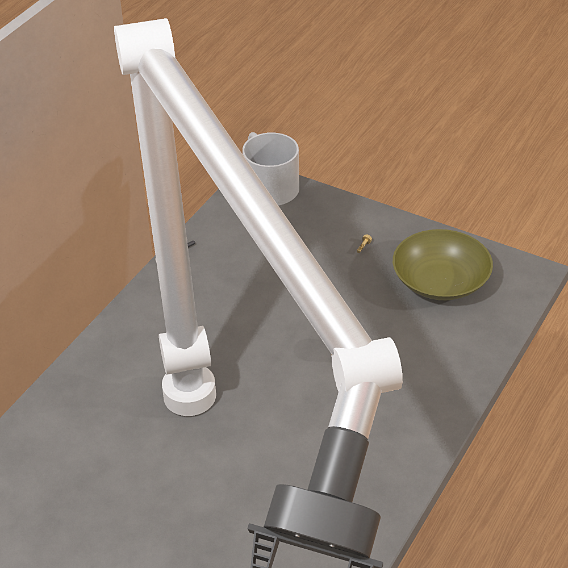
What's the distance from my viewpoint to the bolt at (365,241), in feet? 6.2
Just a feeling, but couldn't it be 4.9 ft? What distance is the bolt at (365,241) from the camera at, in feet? 6.2
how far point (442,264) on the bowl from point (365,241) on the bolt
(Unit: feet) 0.4
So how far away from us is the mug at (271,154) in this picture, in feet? 6.6
